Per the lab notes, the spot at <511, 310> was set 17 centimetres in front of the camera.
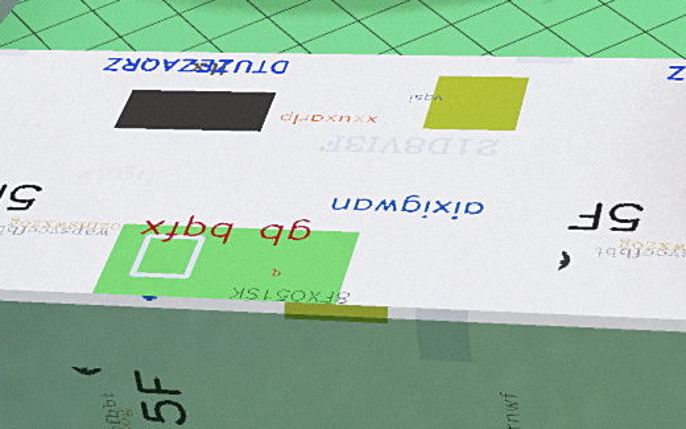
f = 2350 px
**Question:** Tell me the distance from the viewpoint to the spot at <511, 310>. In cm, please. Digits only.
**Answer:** 17

